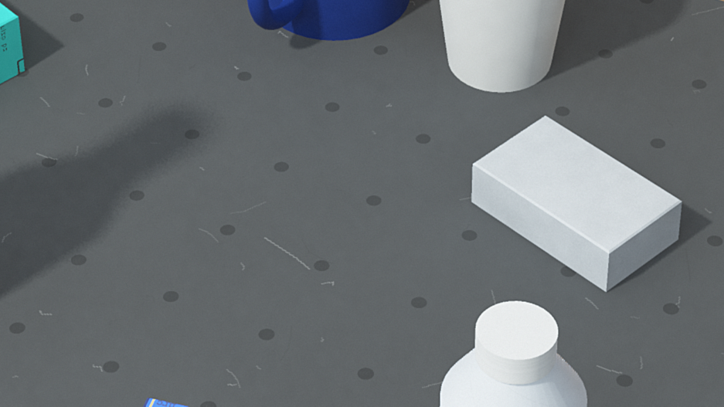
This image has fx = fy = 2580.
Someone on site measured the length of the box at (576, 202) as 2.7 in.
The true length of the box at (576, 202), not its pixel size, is 2.7 in.
